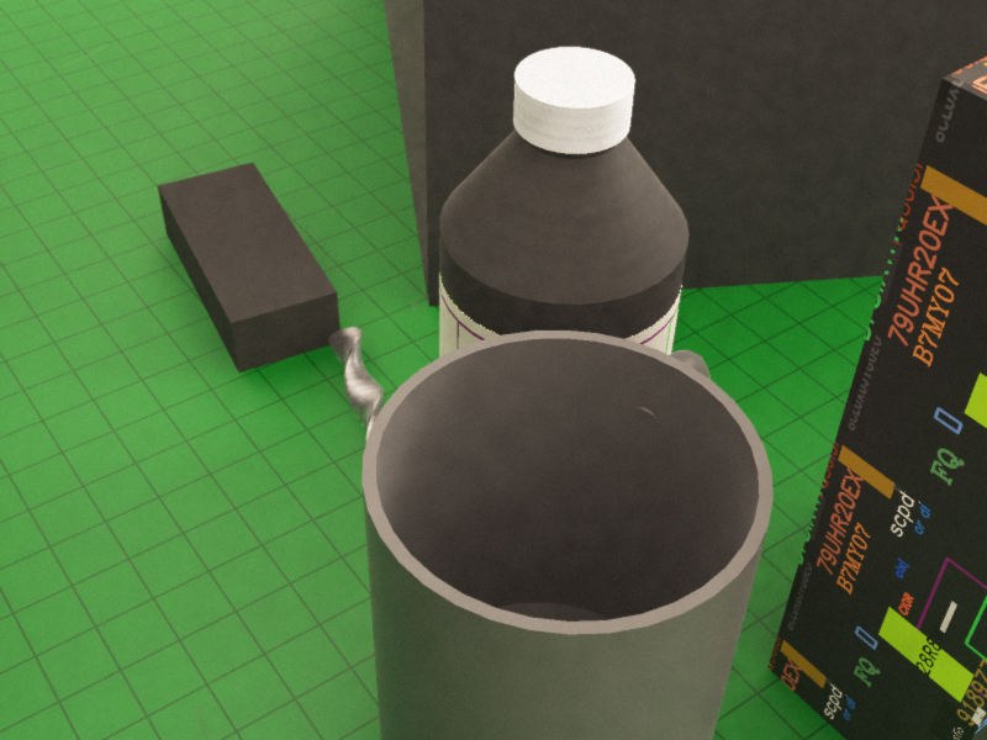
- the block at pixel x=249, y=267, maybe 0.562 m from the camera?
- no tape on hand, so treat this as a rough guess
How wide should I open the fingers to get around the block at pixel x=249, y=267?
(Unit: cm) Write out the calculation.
Distance ≈ 47.1 cm
Endpoints: (196, 289), (300, 235)
Apparent size = √((300 − 196)² + (289 − 235)²) = 117 px
Focal length ≈ 1260 px
Physical size = distance × apparent size / focal length = 47.1 × 117 / 1260 = 4.4 cm
